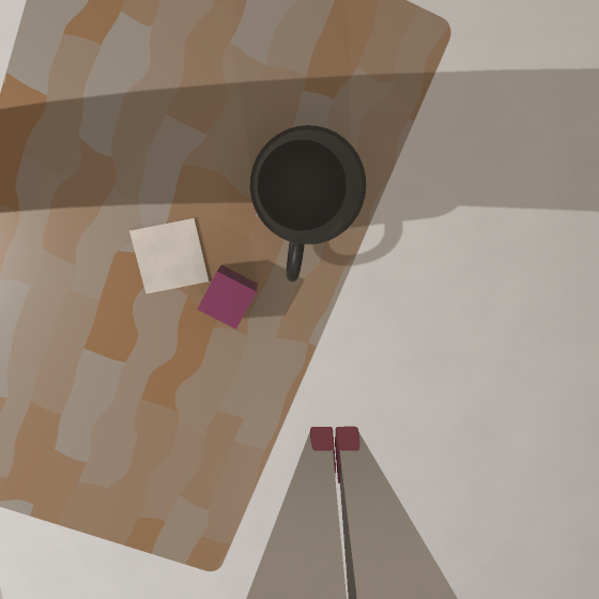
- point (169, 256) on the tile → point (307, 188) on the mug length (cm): 14.2
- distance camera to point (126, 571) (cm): 55.4
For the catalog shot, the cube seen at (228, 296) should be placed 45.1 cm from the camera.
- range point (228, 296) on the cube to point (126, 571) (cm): 33.2
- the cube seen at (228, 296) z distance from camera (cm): 45.6
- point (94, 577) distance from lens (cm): 55.4
